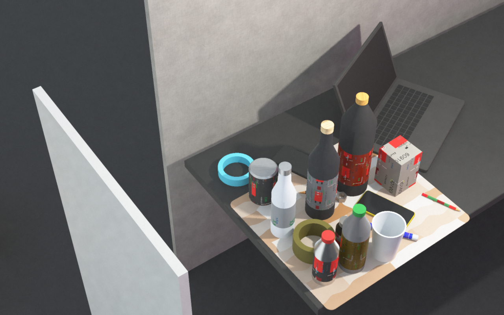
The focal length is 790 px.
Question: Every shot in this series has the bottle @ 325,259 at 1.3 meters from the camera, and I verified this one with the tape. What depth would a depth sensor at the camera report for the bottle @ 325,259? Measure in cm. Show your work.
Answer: Depth ≈ 130.0 cm (from the question)
Answer: 130.0 cm
